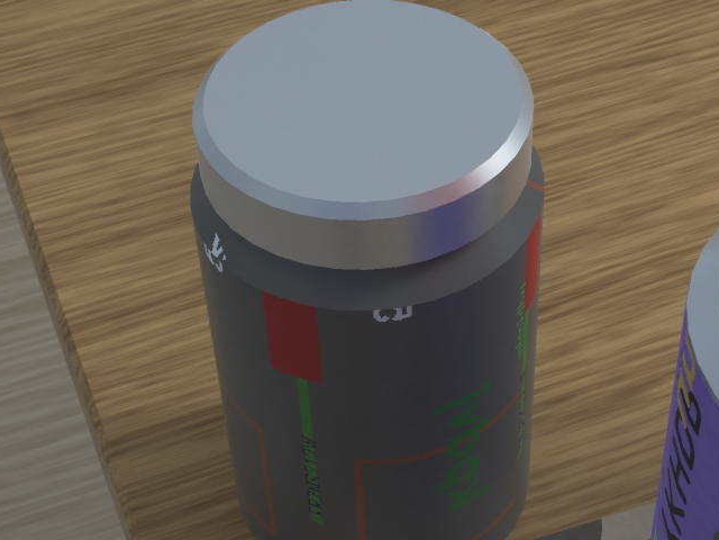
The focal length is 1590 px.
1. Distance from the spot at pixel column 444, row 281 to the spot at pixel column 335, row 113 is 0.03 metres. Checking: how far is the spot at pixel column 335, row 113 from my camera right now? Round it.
0.24 metres.
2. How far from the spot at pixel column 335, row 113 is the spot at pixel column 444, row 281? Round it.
0.03 metres.
